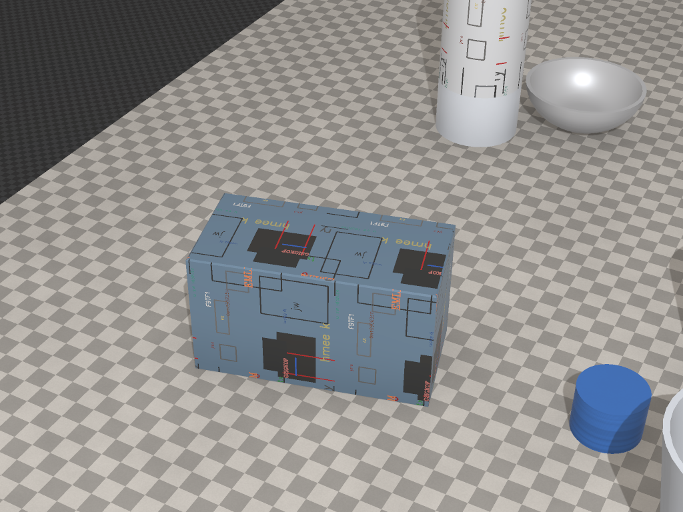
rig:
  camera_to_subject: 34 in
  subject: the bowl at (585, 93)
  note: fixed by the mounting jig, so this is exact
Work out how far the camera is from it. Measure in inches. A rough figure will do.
34

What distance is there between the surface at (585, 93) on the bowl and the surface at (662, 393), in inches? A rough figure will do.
13

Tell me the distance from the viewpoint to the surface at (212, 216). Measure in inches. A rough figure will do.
24

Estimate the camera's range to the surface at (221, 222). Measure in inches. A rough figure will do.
24

